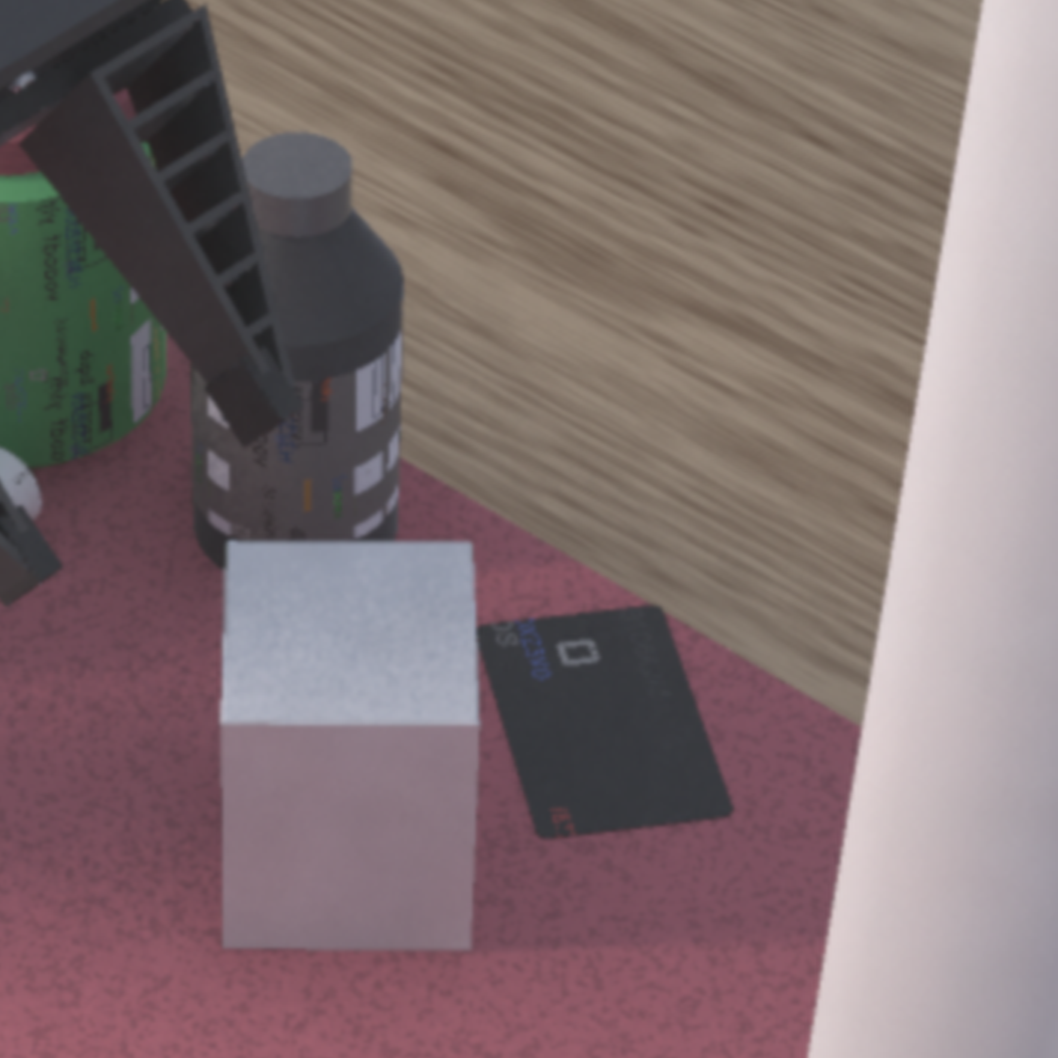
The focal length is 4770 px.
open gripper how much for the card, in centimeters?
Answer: 5
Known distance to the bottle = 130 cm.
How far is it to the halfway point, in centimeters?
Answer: 65
